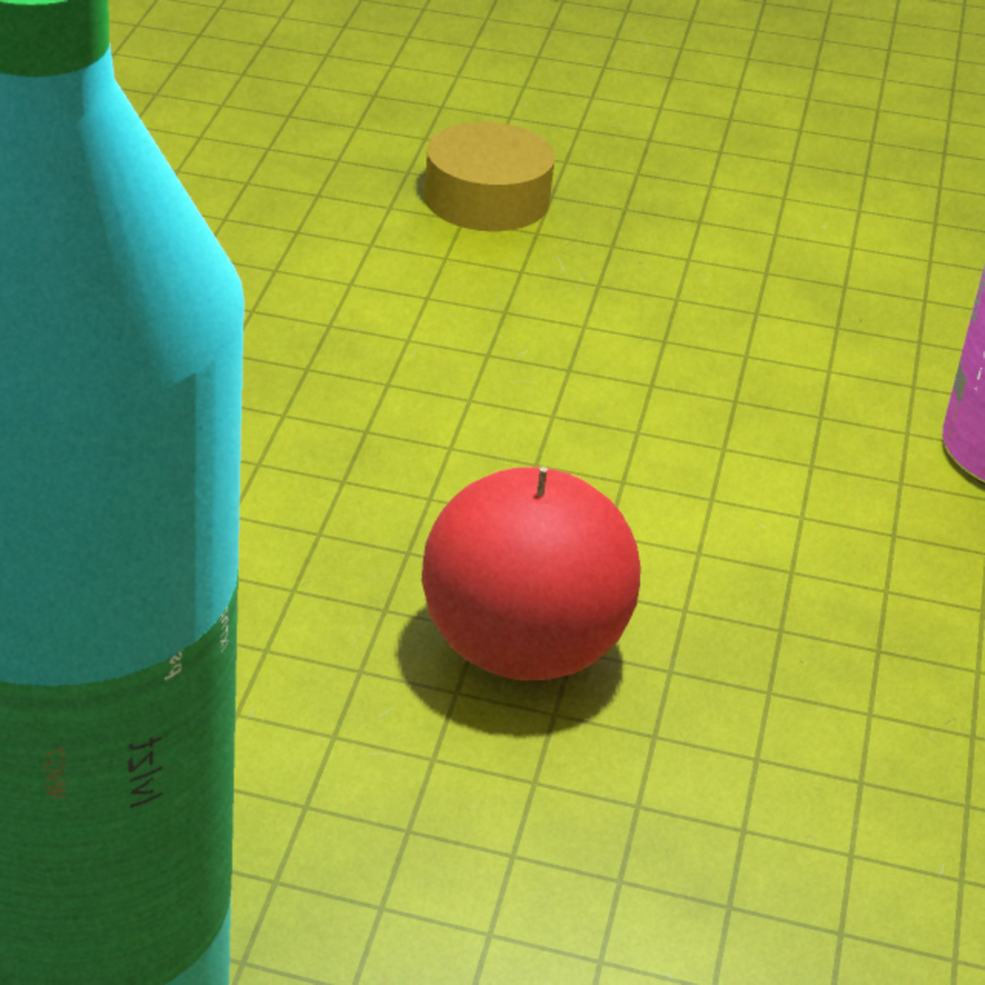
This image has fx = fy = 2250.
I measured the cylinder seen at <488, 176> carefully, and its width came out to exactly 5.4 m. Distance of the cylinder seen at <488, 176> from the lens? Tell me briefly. Roughly 97.1 cm.
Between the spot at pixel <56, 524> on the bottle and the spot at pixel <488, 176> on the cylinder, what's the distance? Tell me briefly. Roughly 52.3 cm in a straight line.
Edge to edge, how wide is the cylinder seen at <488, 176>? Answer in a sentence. 5.4 m can't be right. It looks like about 5.4 cm.
